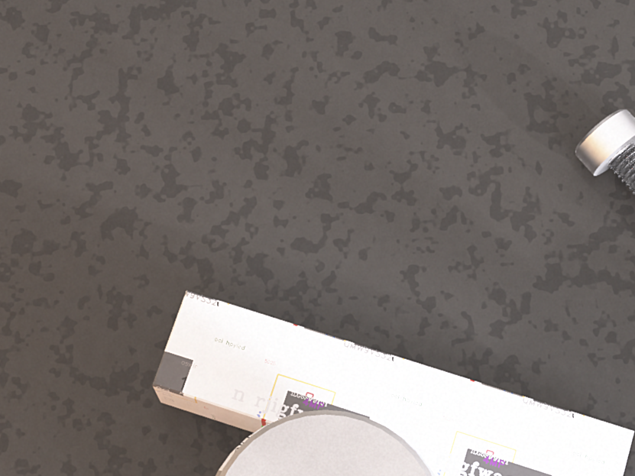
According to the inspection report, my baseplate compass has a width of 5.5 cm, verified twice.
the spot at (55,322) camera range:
65.2 cm
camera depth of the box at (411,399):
60.4 cm
